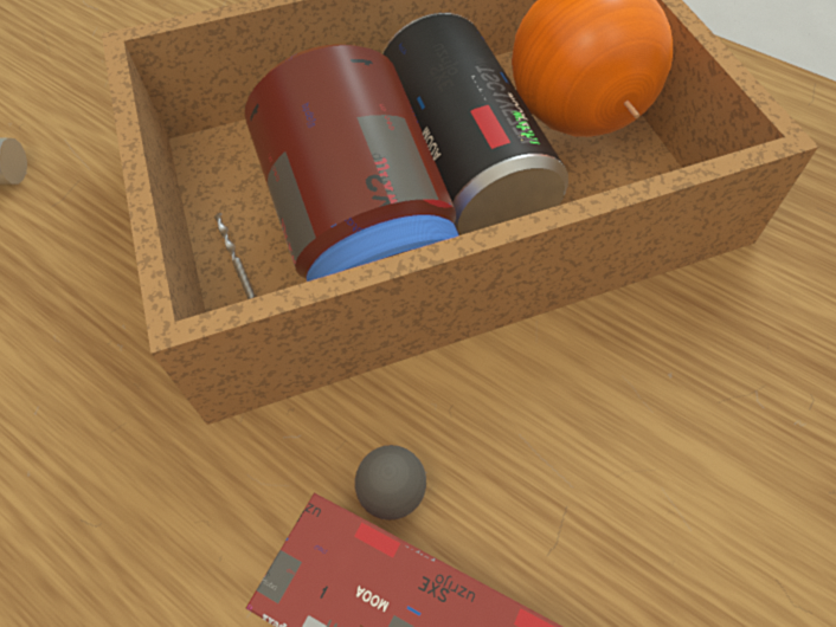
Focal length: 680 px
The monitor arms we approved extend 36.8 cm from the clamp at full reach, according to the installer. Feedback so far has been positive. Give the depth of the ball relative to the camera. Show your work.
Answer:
True size ≈ 2.9 cm
Endpoints: (354, 482), (425, 482)
Apparent size = 425 - 354 = 71 px
Distance = focal length × true size / apparent size = 680 × 2.9 / 71 = 27.8 cm
